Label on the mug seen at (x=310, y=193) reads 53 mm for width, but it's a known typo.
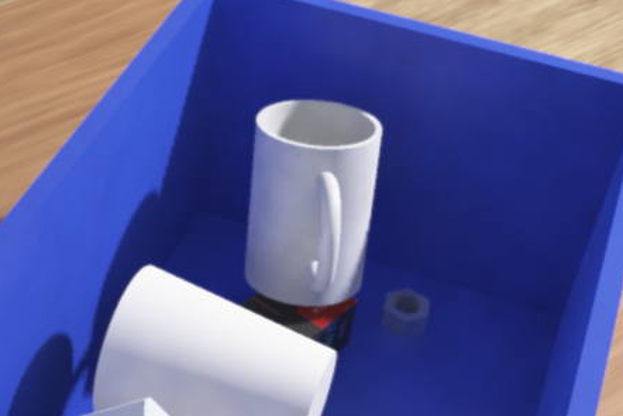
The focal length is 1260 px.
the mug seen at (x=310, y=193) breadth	65 mm
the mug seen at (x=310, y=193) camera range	664 mm
